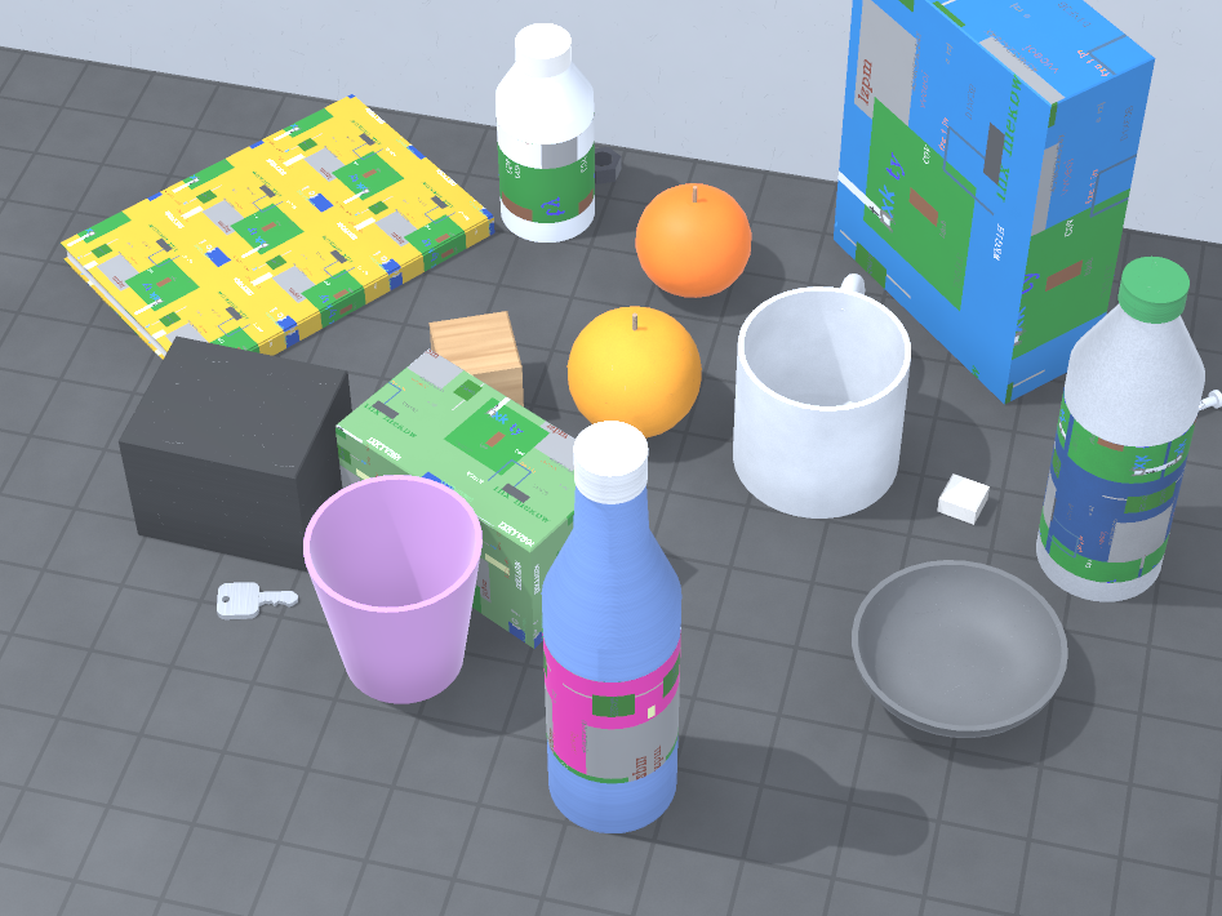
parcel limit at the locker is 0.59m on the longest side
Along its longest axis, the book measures 0.2m.
